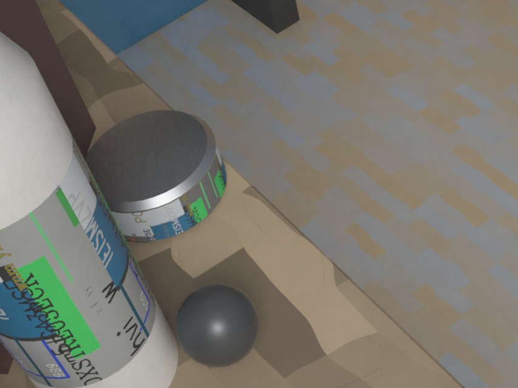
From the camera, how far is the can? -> 51.3 cm
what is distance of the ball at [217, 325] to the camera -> 43.1 cm
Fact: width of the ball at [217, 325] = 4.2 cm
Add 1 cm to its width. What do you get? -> 5.2 cm
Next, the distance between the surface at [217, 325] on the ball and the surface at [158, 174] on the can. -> 12.4 cm
